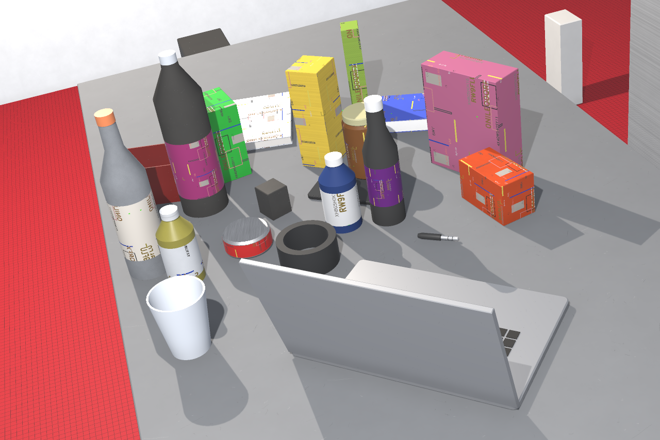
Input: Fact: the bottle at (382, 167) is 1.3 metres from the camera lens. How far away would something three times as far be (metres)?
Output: 3.9 metres.
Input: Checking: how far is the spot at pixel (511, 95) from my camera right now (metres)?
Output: 1.3 metres.
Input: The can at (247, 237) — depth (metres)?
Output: 1.3 metres.
